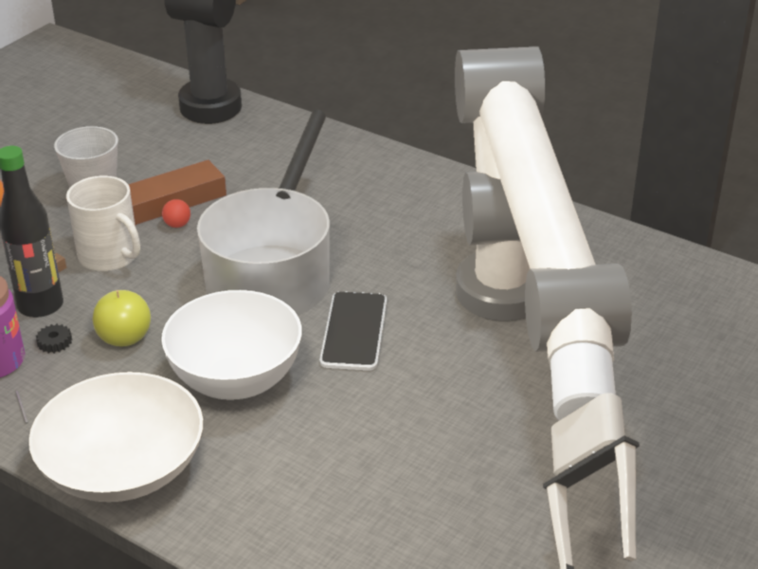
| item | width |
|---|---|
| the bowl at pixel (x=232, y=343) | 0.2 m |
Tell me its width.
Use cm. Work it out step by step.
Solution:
Physical span = 20.0 cm (from the question)
There's nothing to calculate: the width is 20.0 cm.
